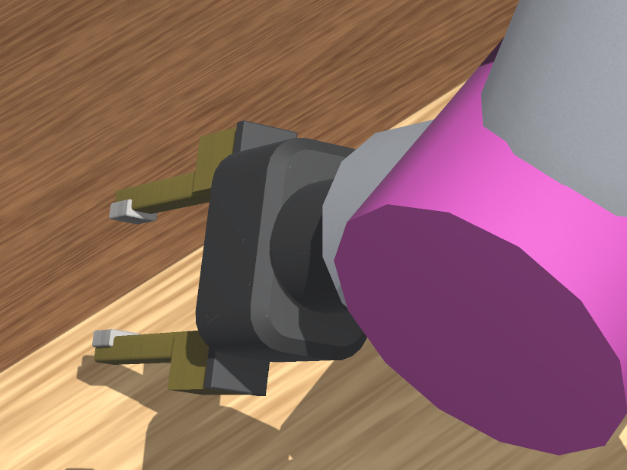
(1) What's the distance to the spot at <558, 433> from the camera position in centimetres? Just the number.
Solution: 46.8
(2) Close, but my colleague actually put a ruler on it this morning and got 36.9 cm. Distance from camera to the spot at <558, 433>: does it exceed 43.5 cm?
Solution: Nope.
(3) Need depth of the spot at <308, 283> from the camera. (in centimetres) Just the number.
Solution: 44.4
